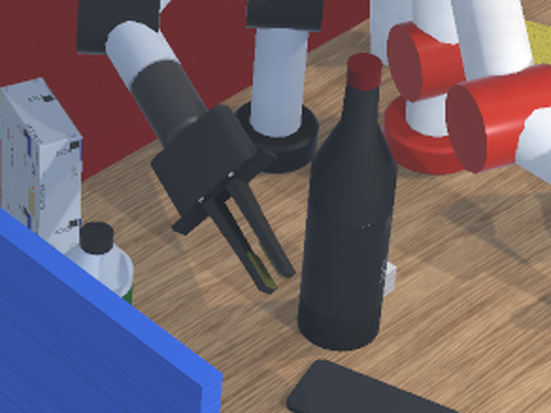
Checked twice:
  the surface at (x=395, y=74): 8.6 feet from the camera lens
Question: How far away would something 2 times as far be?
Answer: 17.2 feet

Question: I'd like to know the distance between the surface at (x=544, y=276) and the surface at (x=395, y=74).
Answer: 0.8 feet

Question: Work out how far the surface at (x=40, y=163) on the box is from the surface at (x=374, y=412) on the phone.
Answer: 1.2 feet

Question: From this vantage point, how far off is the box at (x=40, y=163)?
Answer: 7.8 feet

